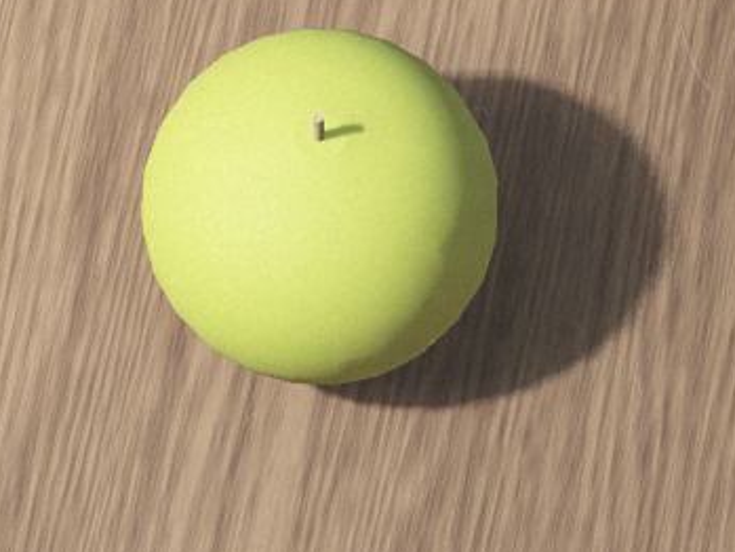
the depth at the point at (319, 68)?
about 1.28 metres
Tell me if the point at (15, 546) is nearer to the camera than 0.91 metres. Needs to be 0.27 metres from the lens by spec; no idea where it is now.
no
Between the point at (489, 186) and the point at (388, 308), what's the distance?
about 0.04 metres
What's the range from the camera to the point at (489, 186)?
about 1.3 metres
